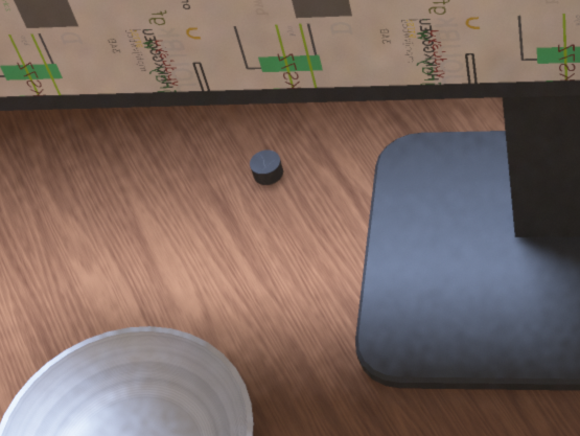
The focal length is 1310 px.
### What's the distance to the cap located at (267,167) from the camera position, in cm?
About 77.6 centimetres.

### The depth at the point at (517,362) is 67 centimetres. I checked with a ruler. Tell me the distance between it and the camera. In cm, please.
67 centimetres.

